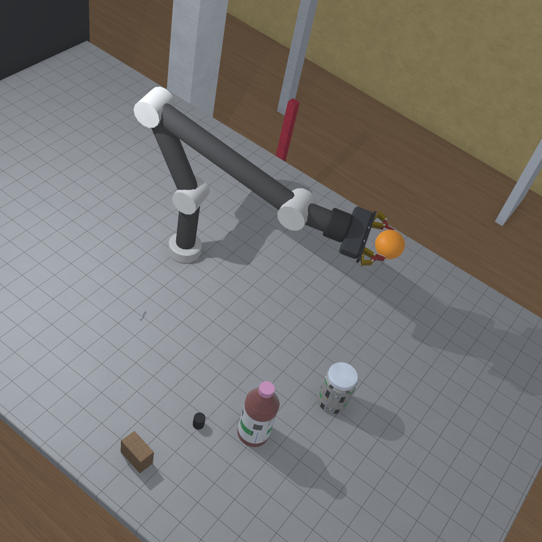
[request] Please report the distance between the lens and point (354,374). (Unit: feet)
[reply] 5 ft.
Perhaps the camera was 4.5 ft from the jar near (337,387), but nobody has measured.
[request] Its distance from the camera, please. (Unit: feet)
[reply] The jar near (337,387) sits about 4.9 ft away.
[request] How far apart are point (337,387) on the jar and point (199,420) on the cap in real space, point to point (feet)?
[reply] Close to 1 ft.
